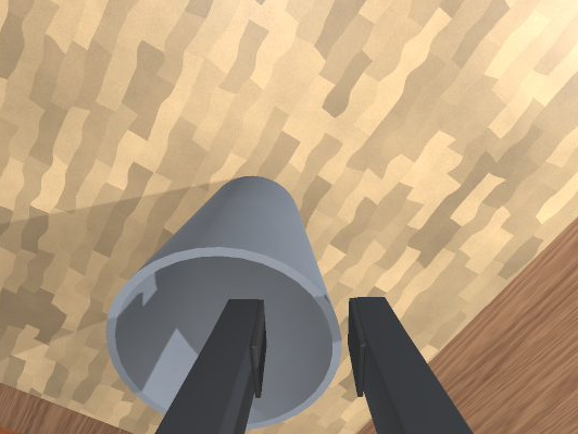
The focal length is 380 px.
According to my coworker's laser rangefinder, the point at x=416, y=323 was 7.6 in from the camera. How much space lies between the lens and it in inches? 7.6 in.
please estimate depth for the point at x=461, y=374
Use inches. Roughly 8.2 in.
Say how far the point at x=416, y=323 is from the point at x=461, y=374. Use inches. Roughly 1.9 in.
